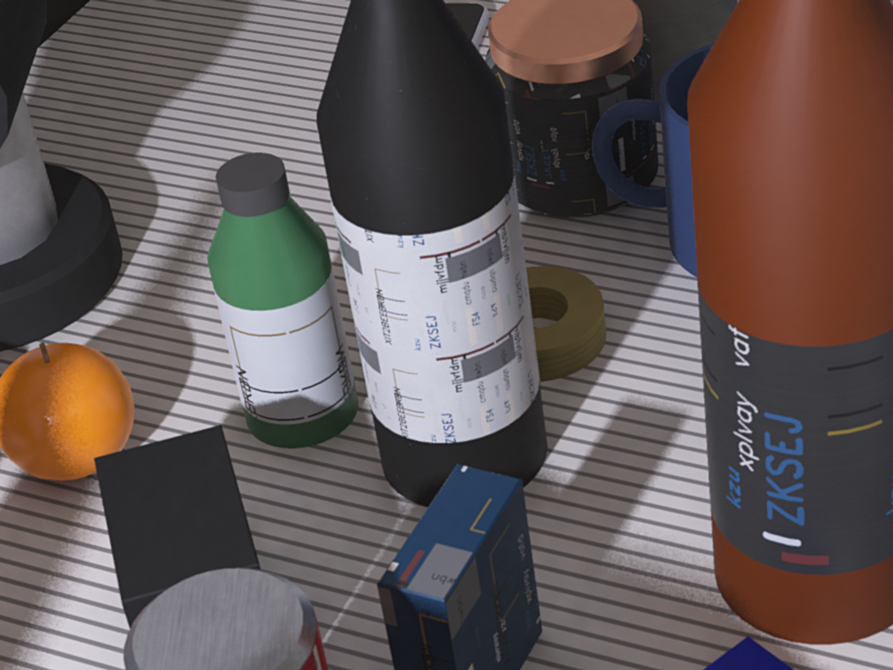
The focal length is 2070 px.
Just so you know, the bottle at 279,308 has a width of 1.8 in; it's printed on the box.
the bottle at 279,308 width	1.8 in
